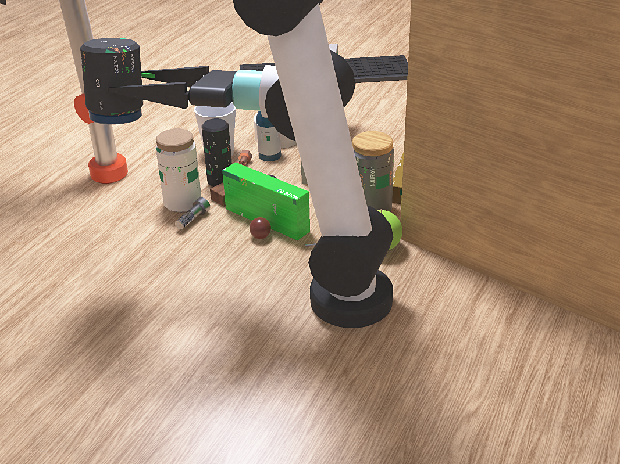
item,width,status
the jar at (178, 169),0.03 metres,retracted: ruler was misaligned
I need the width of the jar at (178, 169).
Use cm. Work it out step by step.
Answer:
Distance from the camera ≈ 156.5 cm
Endpoints: (159, 173), (197, 167)
Span in the image = √((197 - 159)² + (173 - 167)²) = 38 px
Focal length ≈ 830 px
Physical span = distance from the camera × span in the image / focal length = 156.5 × 38 / 830 = 7.2 cm
